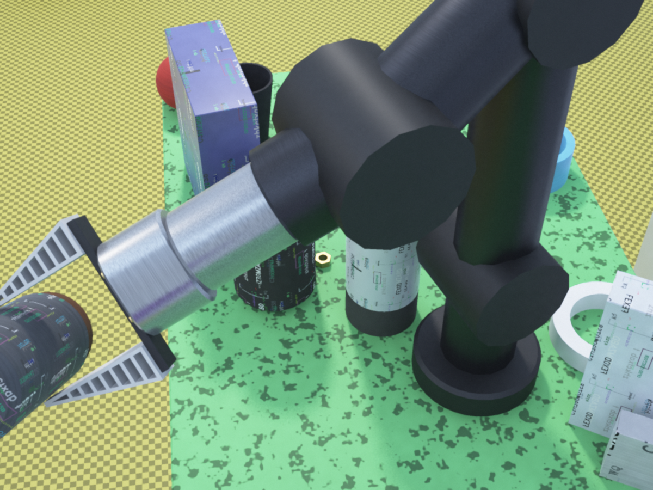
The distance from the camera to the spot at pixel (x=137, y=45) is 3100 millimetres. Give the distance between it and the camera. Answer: 3100 millimetres
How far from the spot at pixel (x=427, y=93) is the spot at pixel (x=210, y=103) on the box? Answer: 464 millimetres
